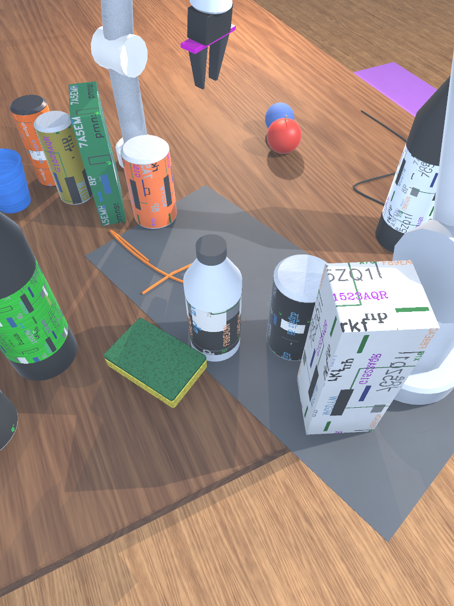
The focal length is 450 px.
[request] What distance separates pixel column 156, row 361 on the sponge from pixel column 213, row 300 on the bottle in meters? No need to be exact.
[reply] My estimate is 0.12 m.
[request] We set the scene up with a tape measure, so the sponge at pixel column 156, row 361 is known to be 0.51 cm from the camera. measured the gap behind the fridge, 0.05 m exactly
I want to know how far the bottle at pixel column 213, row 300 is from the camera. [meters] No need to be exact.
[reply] Roughly 0.45 m.
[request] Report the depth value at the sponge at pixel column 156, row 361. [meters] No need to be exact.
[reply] I think there's been a mix-up: it looks like 0.51 m, not 0.51 cm.
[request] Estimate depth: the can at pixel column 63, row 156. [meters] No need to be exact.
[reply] About 0.65 m.
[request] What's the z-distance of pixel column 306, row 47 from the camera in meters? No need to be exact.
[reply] Pixel column 306, row 47 sits about 1.07 m away.
